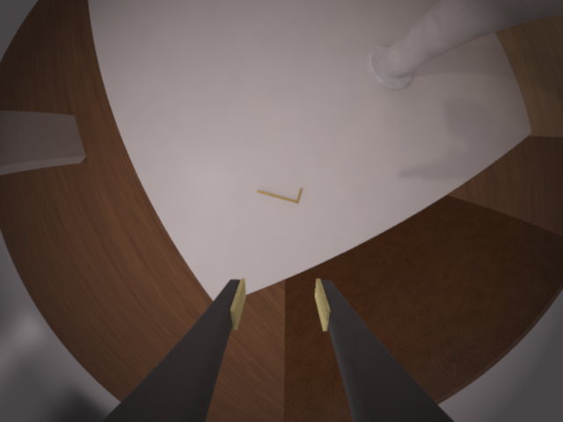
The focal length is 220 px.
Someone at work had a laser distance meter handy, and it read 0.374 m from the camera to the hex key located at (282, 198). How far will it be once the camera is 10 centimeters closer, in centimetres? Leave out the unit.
27.4
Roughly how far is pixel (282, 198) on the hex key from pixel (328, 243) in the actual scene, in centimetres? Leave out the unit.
11.9
